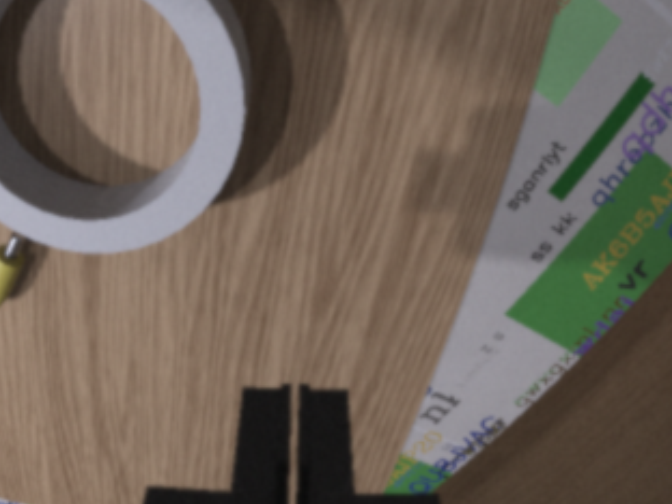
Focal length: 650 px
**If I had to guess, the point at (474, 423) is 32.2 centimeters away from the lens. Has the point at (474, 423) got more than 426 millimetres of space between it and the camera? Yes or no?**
No

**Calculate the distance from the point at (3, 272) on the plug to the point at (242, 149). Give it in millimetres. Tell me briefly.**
Approximately 100 millimetres.

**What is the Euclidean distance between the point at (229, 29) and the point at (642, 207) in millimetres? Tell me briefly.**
I'd say 160 millimetres.

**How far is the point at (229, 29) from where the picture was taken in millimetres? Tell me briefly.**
It's about 166 millimetres away.

